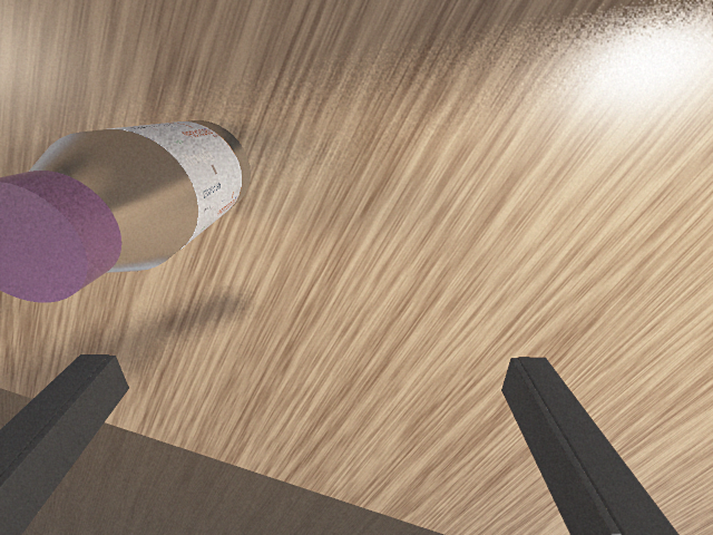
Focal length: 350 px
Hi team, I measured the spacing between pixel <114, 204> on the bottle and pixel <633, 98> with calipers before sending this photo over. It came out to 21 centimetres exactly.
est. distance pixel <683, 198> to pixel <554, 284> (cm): 7
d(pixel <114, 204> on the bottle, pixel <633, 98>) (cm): 21
